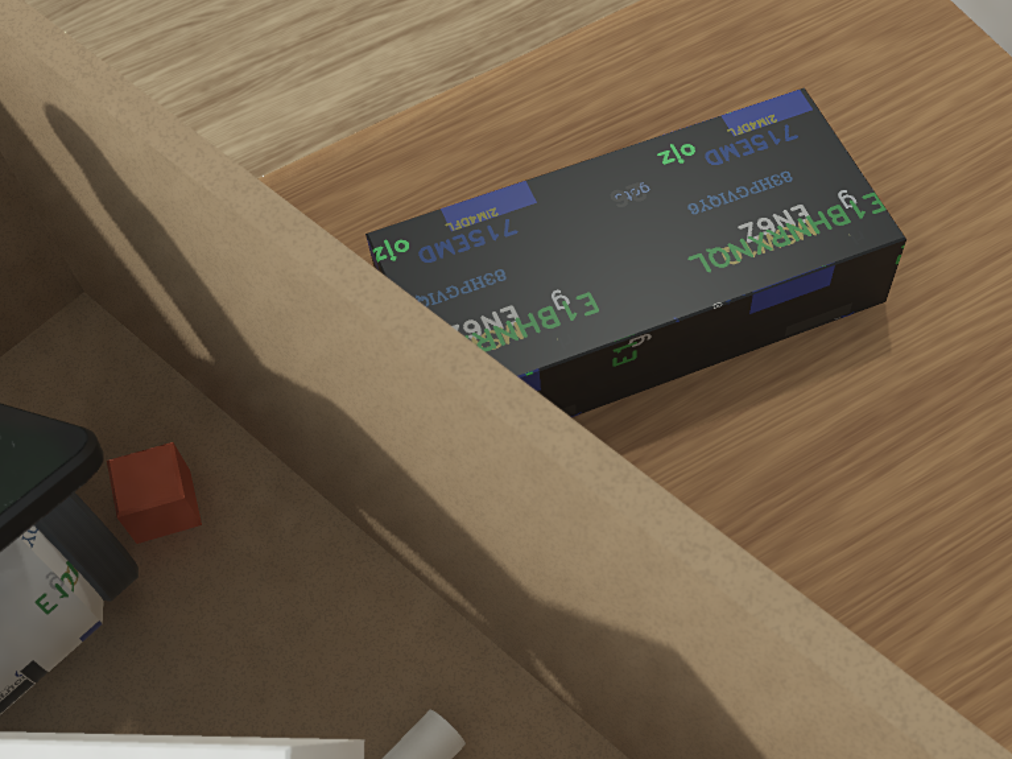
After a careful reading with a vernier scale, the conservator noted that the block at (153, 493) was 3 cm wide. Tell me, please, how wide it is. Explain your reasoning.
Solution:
Actual span = 3.0 cm (given)
No estimate is needed, so the answer is 3.0 cm.
